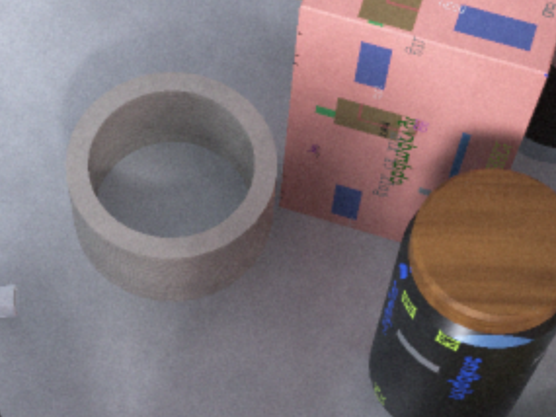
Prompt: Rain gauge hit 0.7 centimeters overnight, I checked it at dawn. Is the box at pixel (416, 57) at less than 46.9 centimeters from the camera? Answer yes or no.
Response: no

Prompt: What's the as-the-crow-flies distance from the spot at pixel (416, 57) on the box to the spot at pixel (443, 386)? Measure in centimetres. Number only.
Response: 13.5

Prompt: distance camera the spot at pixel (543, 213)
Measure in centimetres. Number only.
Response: 57.3

